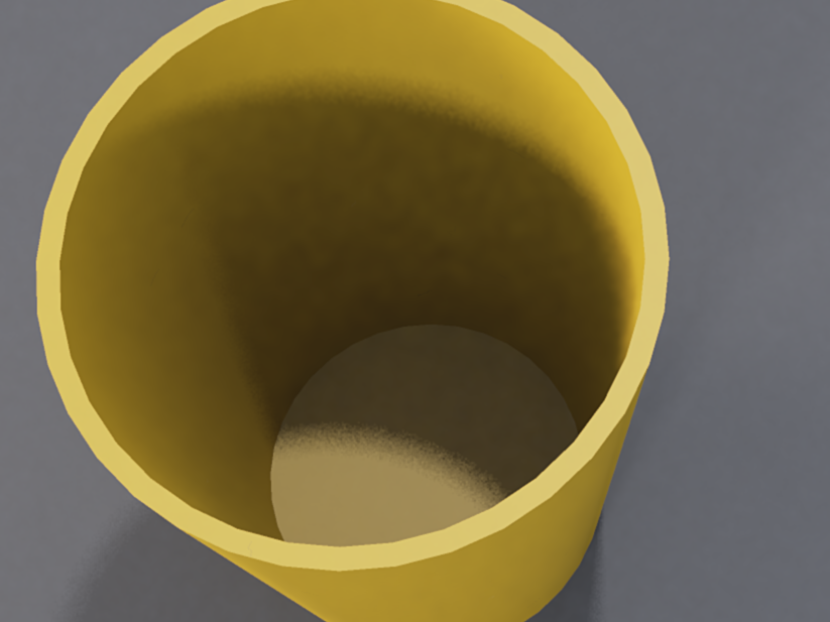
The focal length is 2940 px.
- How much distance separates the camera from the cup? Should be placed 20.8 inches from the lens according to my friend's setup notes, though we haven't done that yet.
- 18.4 inches
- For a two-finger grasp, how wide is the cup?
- 3.2 inches
